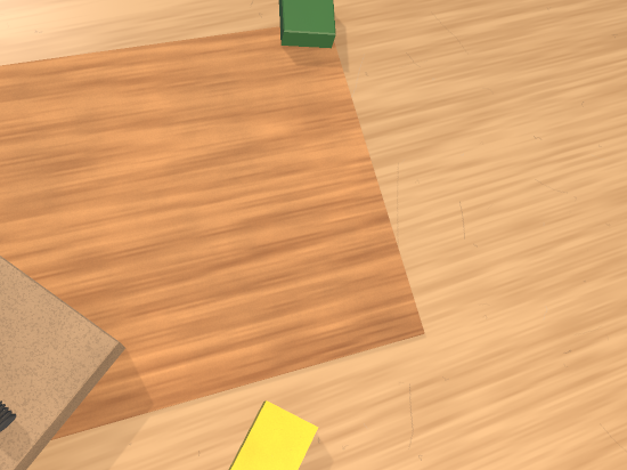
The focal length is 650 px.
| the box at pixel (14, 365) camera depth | 0.33 m |
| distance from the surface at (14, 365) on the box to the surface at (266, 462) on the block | 0.14 m |
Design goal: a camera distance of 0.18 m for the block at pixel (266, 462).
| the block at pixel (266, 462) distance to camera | 0.35 m |
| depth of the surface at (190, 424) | 0.36 m |
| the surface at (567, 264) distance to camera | 0.43 m |
